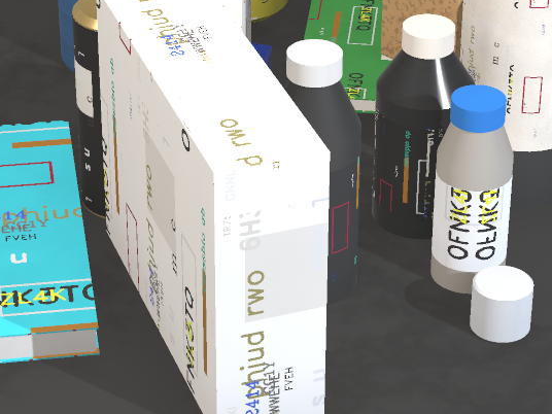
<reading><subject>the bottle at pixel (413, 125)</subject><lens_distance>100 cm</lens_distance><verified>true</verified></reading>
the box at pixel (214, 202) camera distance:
84 cm
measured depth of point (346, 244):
98 cm
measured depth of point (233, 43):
92 cm
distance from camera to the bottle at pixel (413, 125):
100 cm
